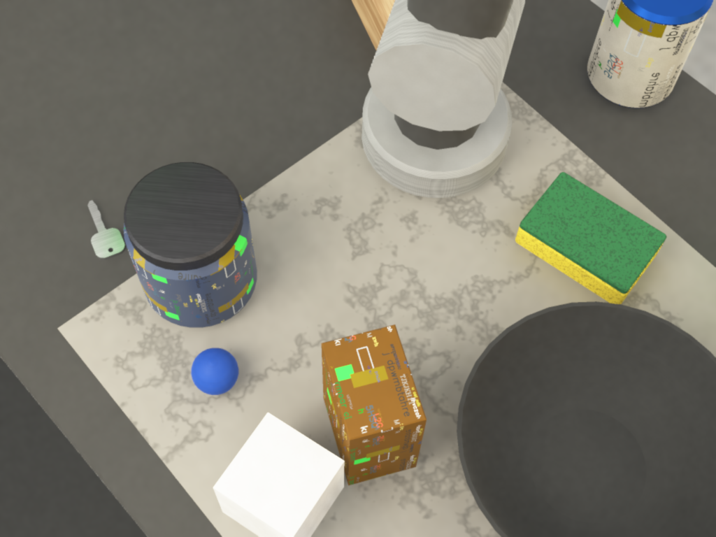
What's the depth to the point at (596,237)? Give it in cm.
75.7cm
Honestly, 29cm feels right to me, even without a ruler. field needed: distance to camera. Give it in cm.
75.7cm
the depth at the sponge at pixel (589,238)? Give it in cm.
75.6cm
